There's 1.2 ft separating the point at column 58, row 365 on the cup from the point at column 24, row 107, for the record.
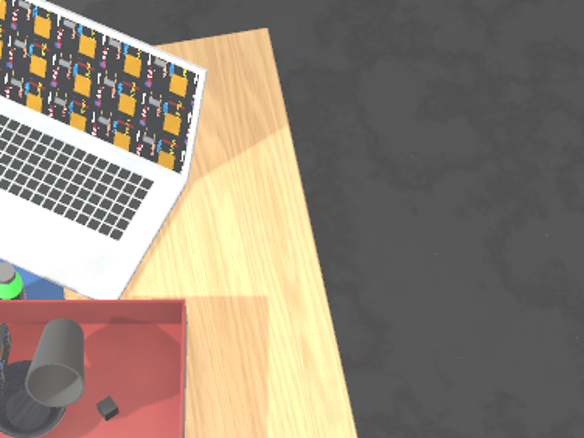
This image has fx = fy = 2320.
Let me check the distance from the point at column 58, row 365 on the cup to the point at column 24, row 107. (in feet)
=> 1.2
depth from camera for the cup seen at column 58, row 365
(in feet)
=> 8.8
